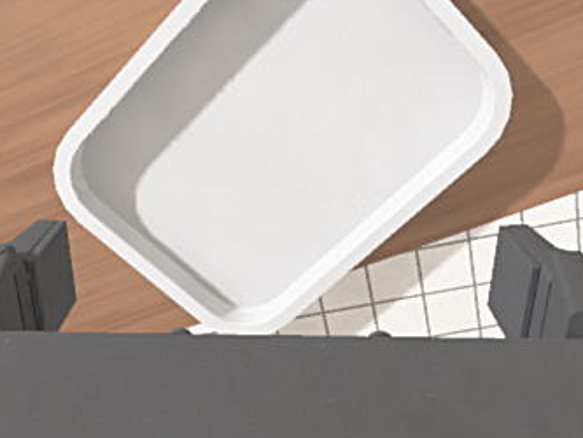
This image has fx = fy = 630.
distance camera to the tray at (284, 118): 26 cm.
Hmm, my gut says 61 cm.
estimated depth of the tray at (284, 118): 26 cm.
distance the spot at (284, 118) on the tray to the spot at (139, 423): 19 cm.
